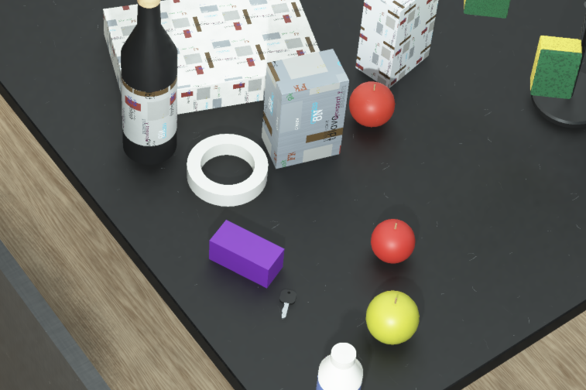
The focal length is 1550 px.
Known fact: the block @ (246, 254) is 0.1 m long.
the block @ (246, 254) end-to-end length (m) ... 0.1
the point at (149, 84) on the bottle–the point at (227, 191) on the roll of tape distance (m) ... 0.19
